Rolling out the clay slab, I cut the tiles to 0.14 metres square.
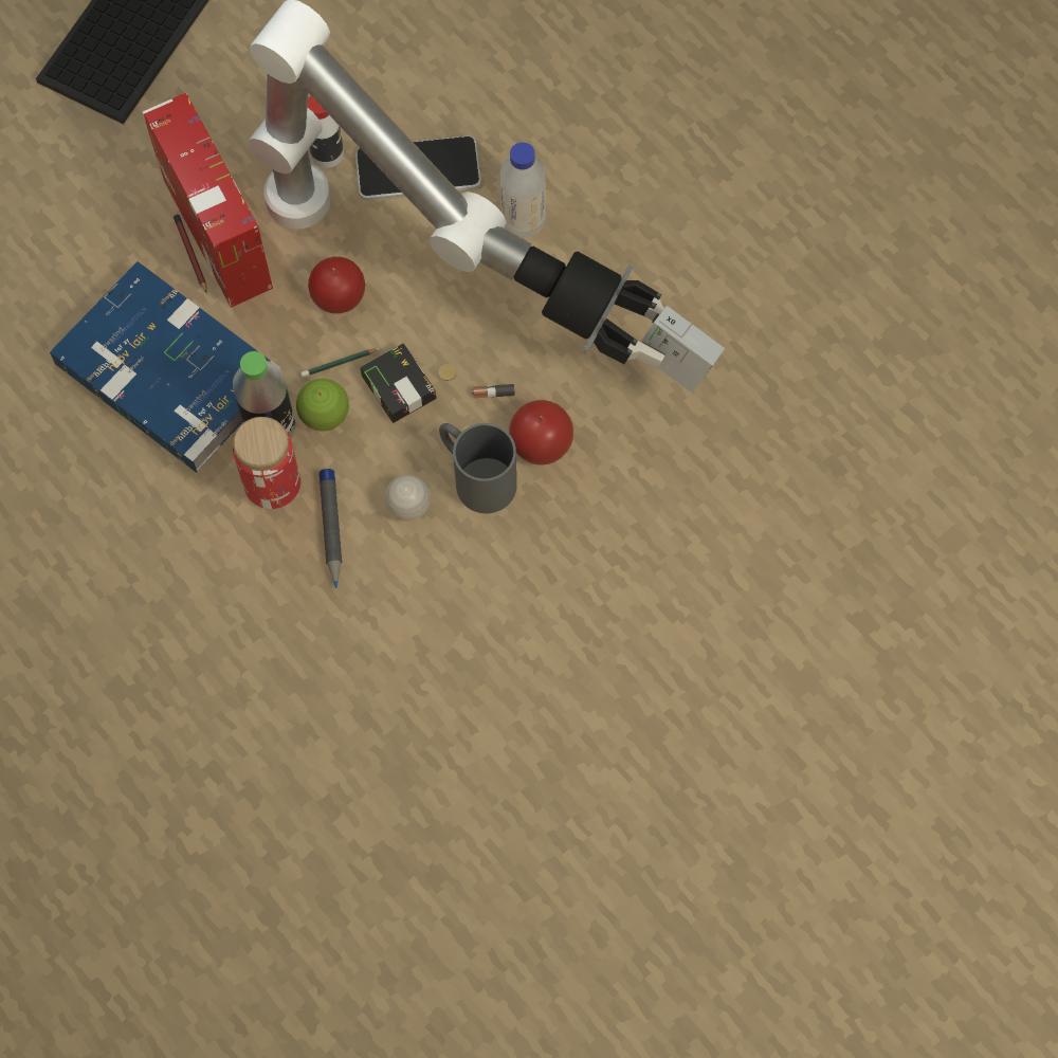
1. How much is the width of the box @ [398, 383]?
0.06 metres
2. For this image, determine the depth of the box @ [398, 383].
2.76 metres
